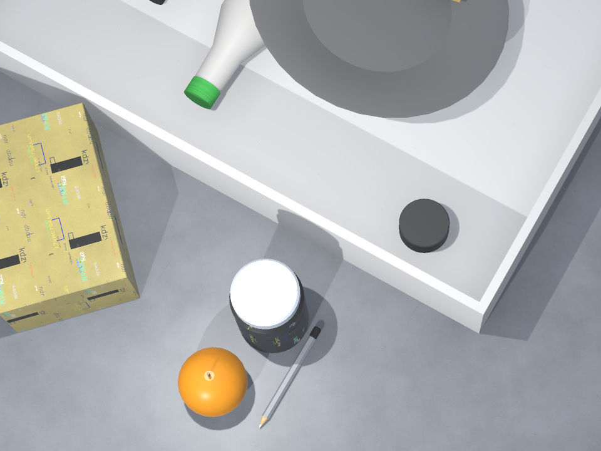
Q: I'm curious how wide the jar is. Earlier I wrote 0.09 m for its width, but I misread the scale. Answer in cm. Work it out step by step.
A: Depth ≈ 134.9 cm
Edge pixels: (235, 319), (303, 292)
Apparent span = √((303 − 235)² + (319 − 292)²) = 73 px
Focal length ≈ 1550 px
Real span = depth × apparent span / focal length = 134.9 × 73 / 1550 = 6.4 cm
